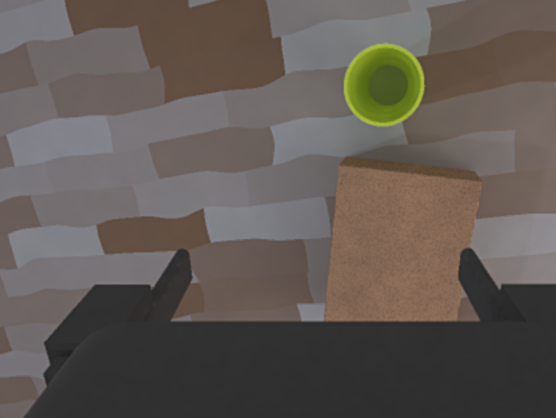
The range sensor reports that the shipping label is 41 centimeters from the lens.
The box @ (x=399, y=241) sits 44.7 centimeters from the camera.
